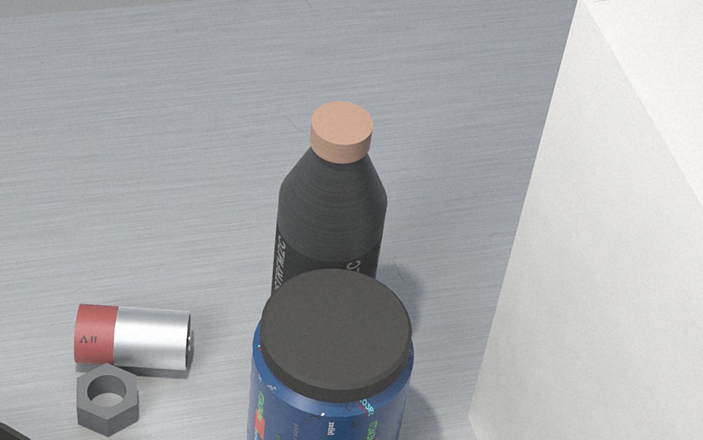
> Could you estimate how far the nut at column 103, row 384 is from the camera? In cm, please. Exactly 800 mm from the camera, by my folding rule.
80
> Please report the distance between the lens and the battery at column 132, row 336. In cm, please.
79.7
